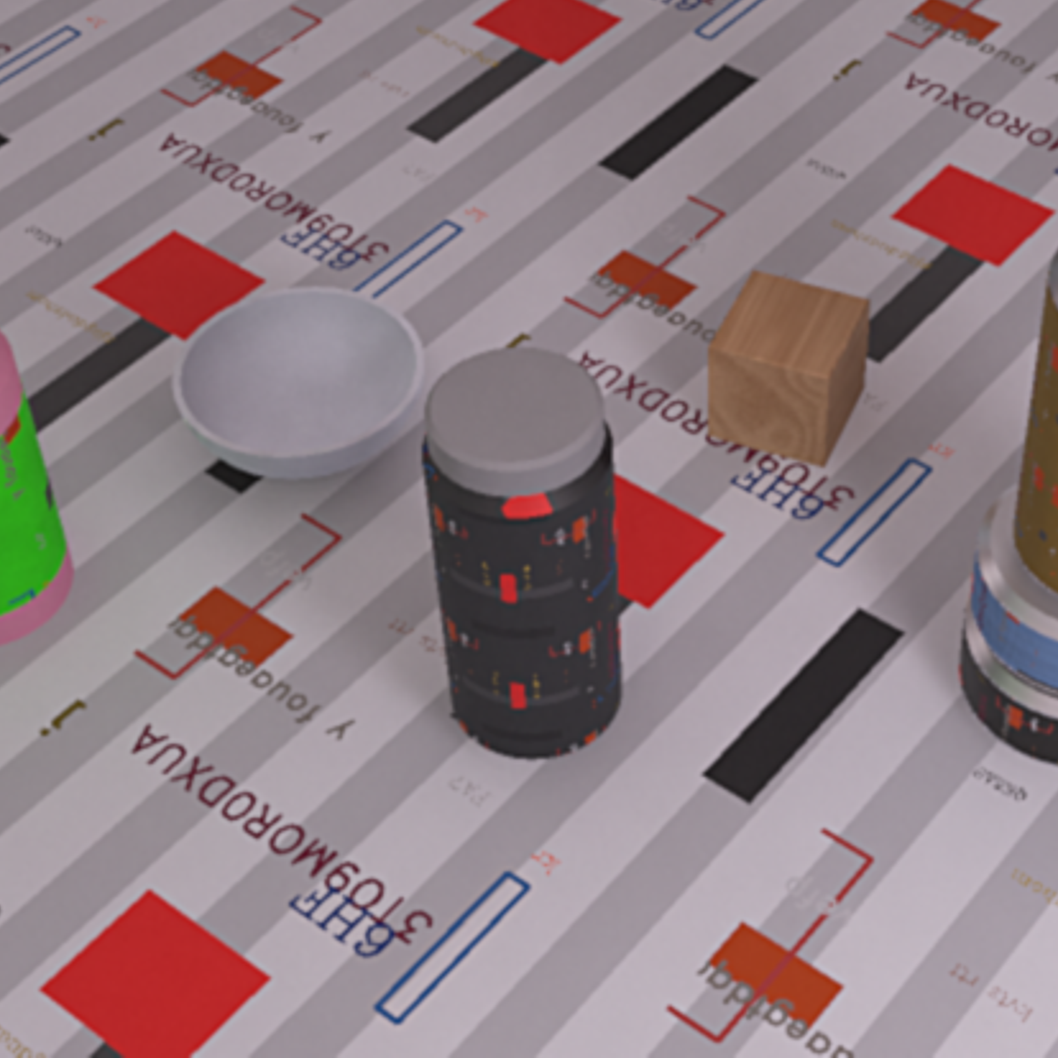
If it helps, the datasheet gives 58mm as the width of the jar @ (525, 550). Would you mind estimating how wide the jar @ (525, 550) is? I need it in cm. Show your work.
Actual size = 5.8 cm (as stated)
Answer: 5.8 cm
